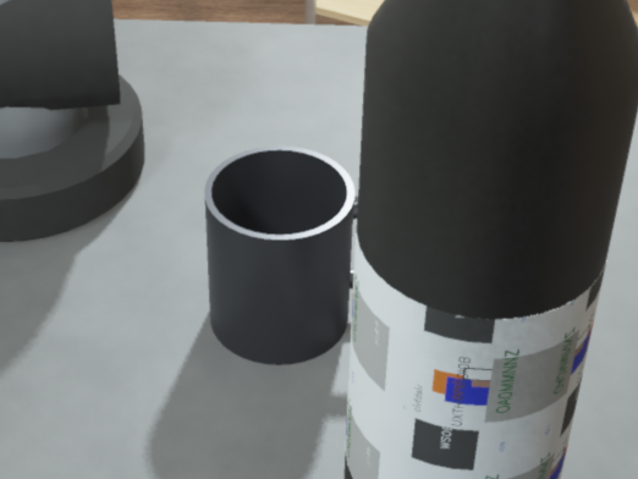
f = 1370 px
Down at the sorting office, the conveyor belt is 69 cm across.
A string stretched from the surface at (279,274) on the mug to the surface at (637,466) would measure 18 cm.
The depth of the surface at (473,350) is 46 cm.
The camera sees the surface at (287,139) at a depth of 78 cm.
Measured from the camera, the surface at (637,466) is 60 cm away.
